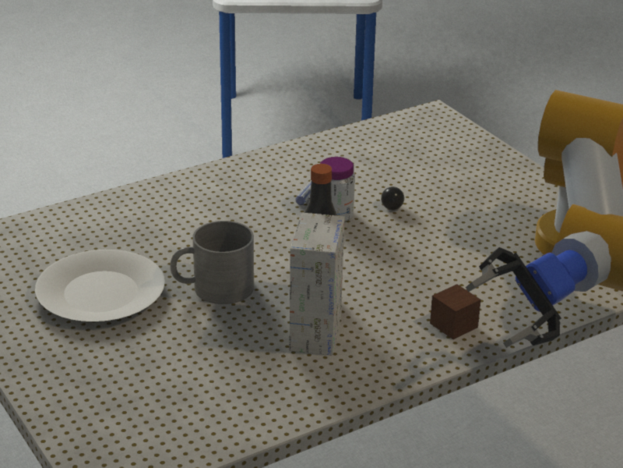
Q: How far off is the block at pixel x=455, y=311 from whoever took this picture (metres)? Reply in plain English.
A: Its depth is about 1.91 m.
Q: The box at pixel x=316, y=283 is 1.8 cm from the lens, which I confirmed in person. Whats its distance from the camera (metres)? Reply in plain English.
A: I think there's been a mix-up: it looks like 1.84 m, not 1.8 cm.
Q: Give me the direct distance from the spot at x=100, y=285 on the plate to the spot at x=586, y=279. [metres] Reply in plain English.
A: It comes to 0.73 m.
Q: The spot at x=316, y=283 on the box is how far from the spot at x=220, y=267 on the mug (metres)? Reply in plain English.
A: Looks like 0.19 m.
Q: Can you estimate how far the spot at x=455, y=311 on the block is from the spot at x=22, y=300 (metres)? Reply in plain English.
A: Straight line: 0.65 m.
